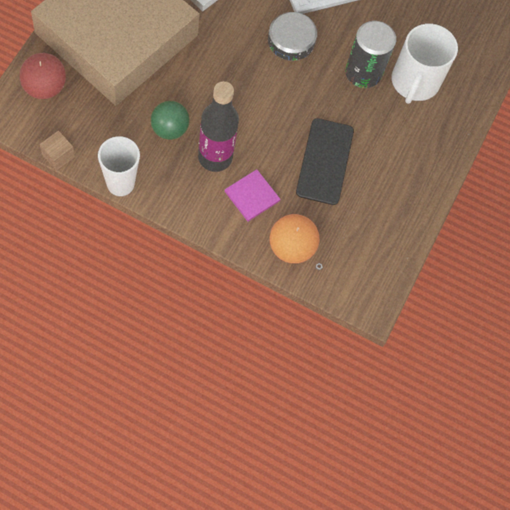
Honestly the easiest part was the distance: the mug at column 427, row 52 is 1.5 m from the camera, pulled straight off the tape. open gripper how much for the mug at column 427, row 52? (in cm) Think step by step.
Distance from the camera = 150.0 cm (from the question)
Opposite edges: (400, 53), (446, 75)
Apparent span = sqrt((446 - 400)**2 + (75 - 53)**2) = 51 px
Focal length ~ 1050 px
Actual span = distance from the camera * apparent span / focal length = 150.0 * 51 / 1050 = 7.3 cm
